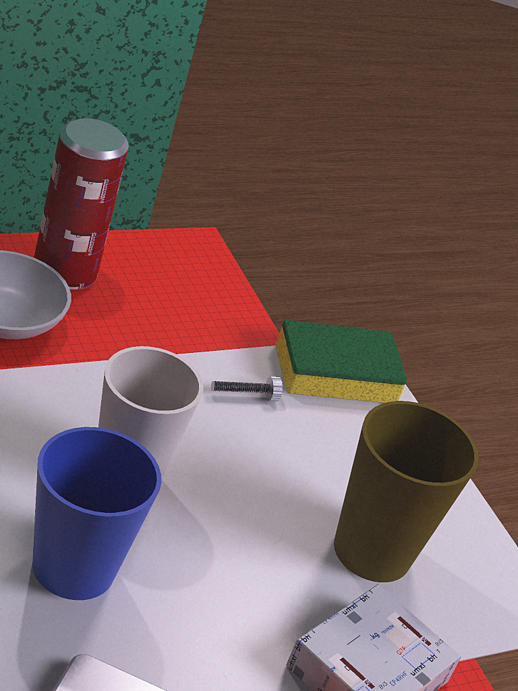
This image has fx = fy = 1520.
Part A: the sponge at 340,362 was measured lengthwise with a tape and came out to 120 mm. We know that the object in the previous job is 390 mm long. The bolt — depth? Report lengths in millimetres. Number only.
1391
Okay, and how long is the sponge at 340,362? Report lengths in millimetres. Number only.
120
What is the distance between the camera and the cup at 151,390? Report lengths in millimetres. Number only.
1255
